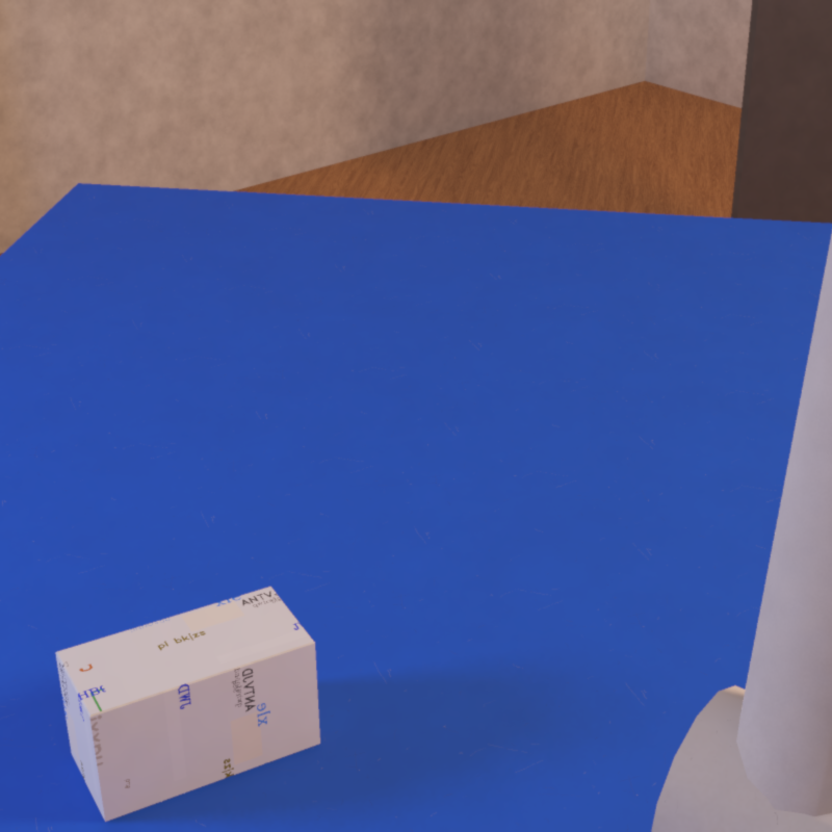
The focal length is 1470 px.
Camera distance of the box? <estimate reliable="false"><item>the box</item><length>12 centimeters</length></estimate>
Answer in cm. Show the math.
Real size ≈ 14.8 cm
Opposite edges: (70, 740), (315, 664)
Apparent size = sqrt((315 - 70)^2 + (740 - 664)^2) = 257 px
Depth = focal length * real size / apparent size = 1470 * 14.8 / 257 = 84.7 cm
